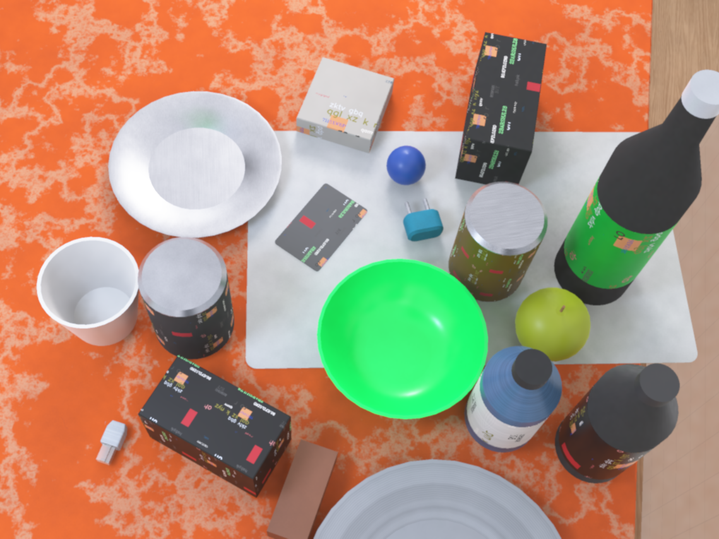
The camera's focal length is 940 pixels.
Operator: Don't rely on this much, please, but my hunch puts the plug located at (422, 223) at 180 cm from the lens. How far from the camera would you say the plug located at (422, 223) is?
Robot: 92 cm
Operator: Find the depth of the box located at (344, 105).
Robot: 97.2 cm
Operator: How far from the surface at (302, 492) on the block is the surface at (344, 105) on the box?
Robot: 39.9 cm
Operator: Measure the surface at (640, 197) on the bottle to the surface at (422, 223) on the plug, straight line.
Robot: 23.8 cm
